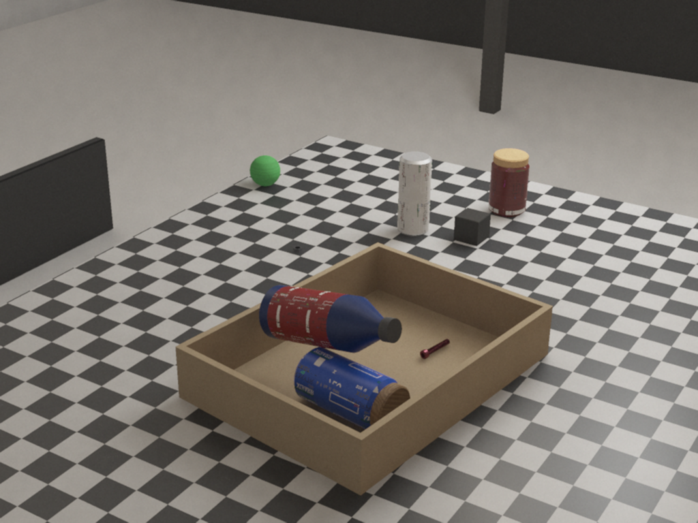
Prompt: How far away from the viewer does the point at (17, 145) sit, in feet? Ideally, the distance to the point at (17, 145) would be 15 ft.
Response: 13

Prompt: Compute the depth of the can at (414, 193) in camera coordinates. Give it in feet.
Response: 5.9

